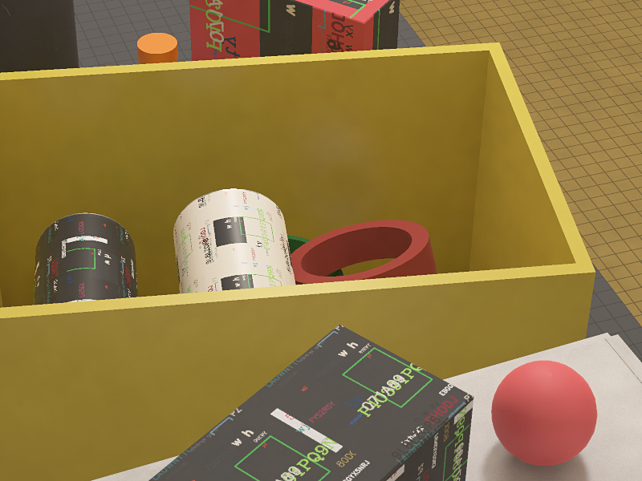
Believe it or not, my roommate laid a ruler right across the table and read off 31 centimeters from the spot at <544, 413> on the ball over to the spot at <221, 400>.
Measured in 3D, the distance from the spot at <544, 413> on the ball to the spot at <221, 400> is 31 centimeters.
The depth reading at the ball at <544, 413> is 61.9 centimeters.
